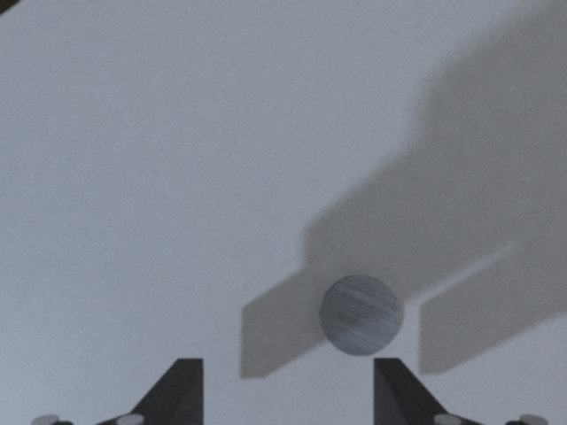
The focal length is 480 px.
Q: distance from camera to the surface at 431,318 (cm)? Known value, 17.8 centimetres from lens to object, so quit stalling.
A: 17.8
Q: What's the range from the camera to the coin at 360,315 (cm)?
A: 17.5
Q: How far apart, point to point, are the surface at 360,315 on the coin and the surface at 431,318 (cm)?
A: 2.8
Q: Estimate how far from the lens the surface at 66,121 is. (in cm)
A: 17.7
